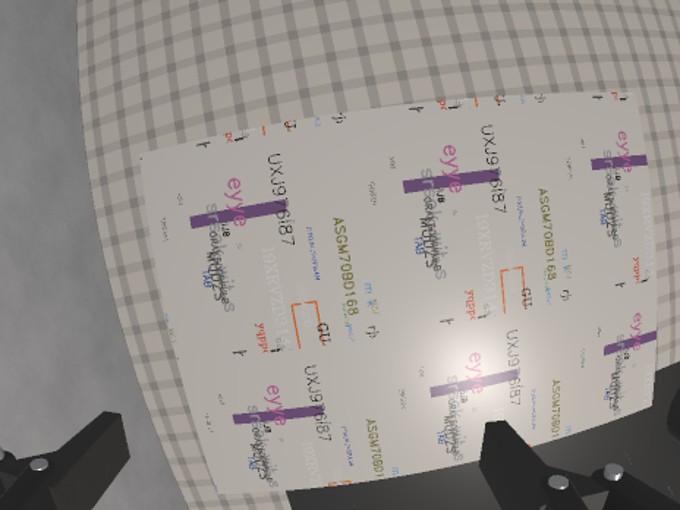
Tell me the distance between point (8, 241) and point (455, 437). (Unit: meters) 0.371 metres
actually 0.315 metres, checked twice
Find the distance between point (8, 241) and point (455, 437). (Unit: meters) 0.315 metres
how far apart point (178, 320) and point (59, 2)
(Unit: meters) 0.377 metres
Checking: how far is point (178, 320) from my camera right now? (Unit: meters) 0.19 metres
